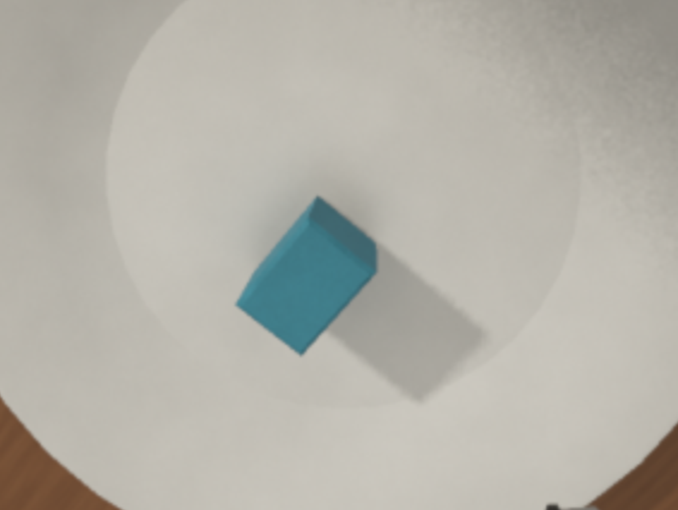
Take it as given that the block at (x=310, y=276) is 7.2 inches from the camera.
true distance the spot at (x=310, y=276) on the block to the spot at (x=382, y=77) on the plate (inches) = 2.6
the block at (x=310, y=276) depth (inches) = 7.2
